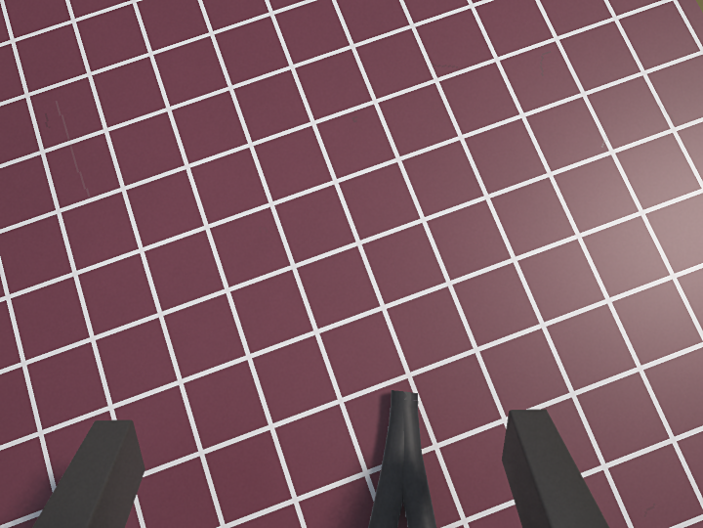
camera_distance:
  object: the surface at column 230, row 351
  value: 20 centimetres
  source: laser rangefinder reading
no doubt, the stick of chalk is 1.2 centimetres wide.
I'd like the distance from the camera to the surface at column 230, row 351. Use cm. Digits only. 20
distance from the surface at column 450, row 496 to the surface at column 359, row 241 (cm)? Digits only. 8.6
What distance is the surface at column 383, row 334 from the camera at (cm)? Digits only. 20
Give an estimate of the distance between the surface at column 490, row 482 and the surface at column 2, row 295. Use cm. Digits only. 17.2
